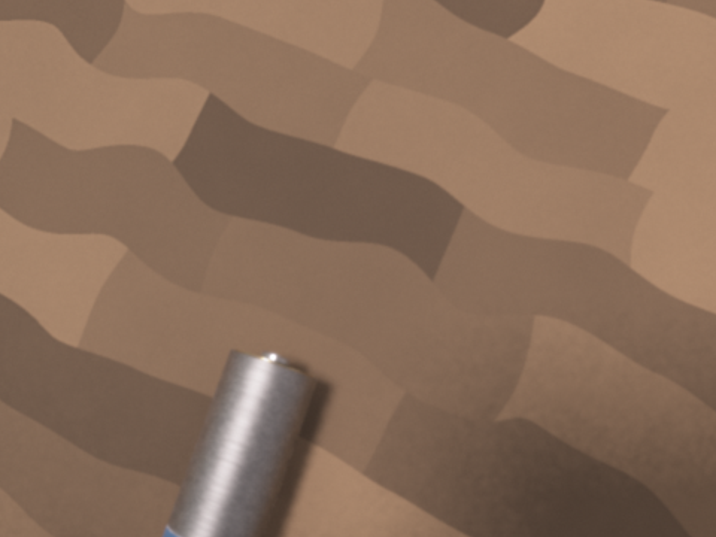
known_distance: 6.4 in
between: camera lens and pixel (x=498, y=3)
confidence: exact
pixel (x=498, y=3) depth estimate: 6.4 in
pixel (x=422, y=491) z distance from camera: 5.6 in
